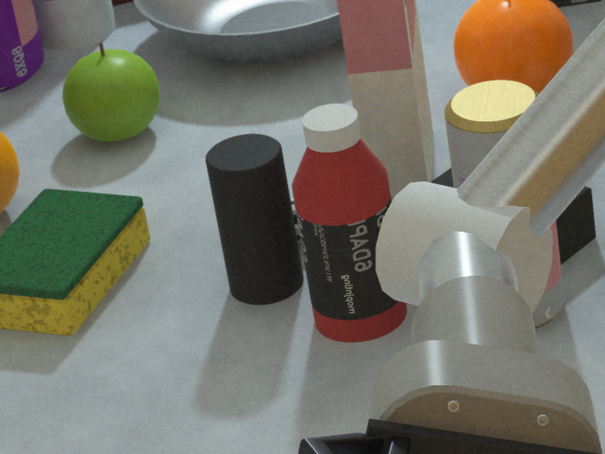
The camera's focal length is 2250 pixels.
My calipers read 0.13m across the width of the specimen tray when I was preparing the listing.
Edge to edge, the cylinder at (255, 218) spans 0.04m.
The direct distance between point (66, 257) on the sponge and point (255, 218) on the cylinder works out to 0.12m.
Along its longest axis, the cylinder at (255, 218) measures 0.1m.
